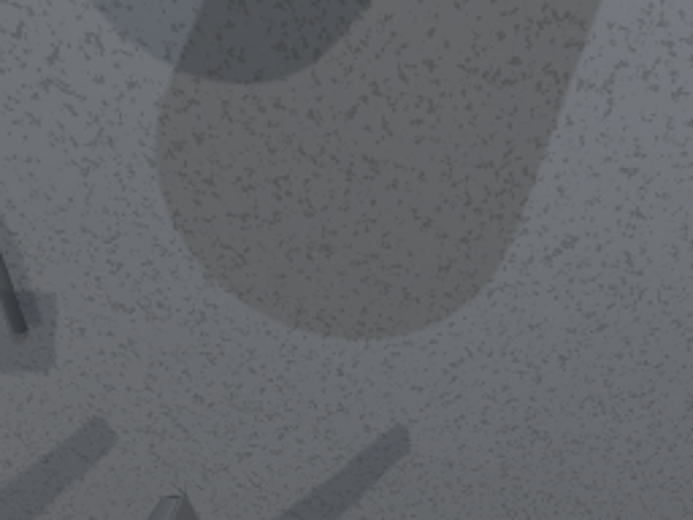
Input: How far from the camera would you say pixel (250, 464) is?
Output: About 262 mm.
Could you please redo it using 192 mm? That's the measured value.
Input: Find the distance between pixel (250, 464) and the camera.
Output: The depth is 192 mm.
